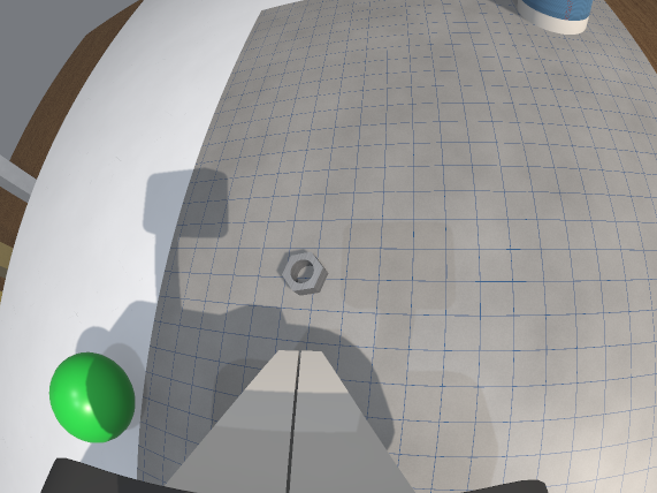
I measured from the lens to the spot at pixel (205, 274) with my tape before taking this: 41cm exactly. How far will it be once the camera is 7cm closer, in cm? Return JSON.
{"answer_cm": 34}

